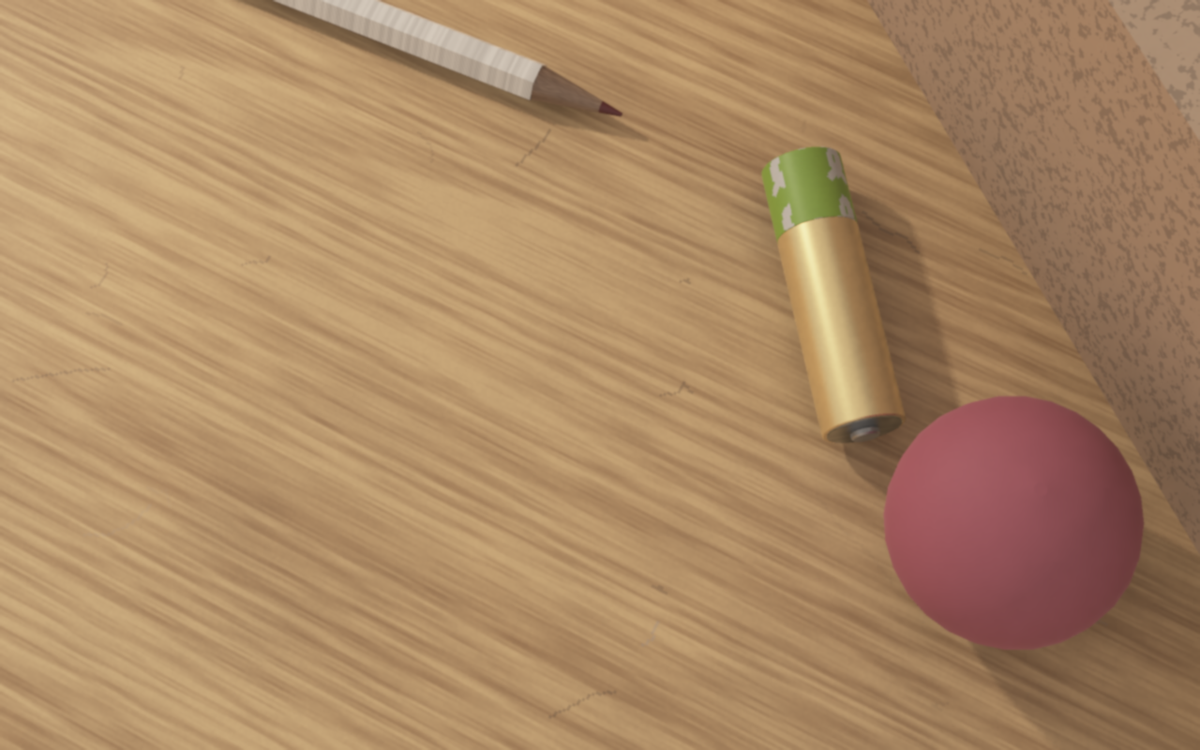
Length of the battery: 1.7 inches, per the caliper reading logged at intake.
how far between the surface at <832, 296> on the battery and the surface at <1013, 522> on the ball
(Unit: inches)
It comes to 1.8 inches.

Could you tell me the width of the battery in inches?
0.5 inches wide.

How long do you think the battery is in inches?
I'll go with the given 1.7 inches.

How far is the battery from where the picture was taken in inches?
9.8 inches from the camera.

